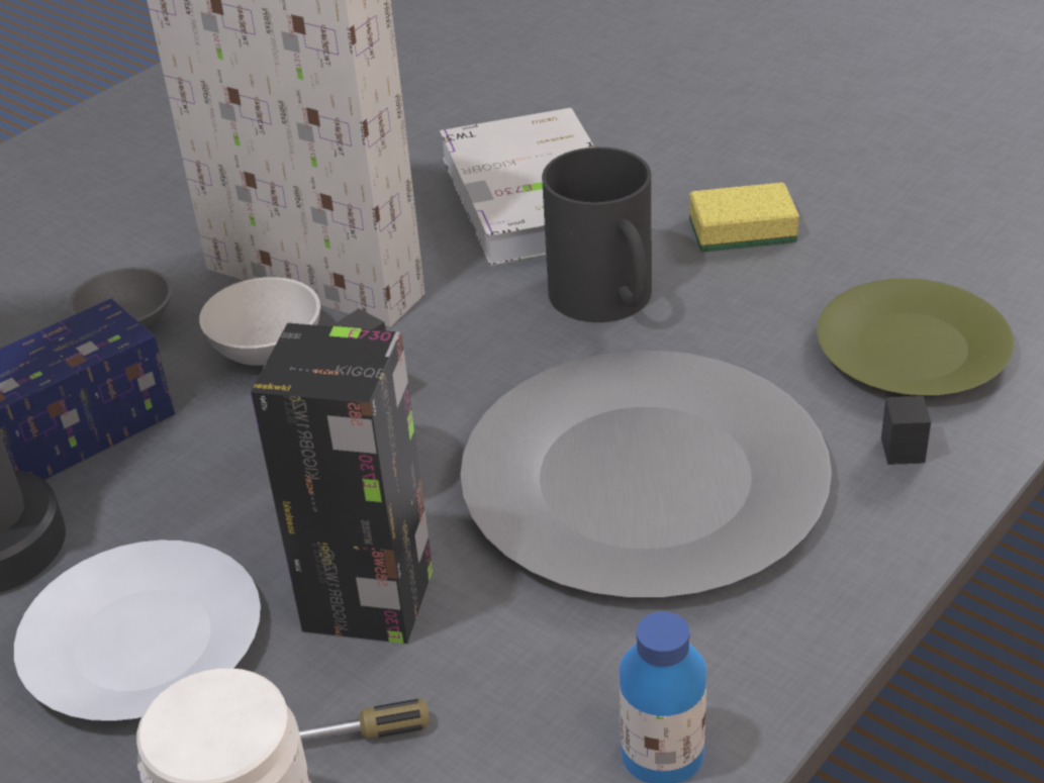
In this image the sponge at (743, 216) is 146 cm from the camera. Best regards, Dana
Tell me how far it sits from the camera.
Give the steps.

Depth = 146.0 cm, as given
No estimate is needed, so the answer is 146.0 cm.
